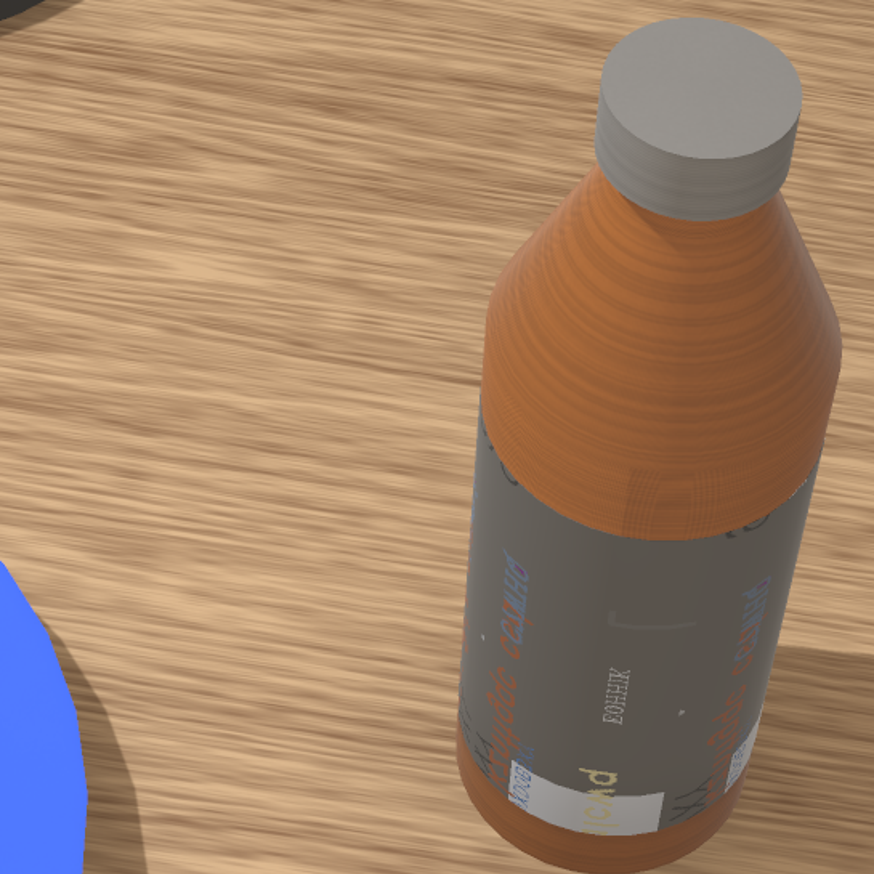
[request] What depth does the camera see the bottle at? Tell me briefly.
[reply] Around 42.6 cm.
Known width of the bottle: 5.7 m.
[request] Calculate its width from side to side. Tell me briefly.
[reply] About 5.7 cm, going by the photo. Is 5.7 m a typo?
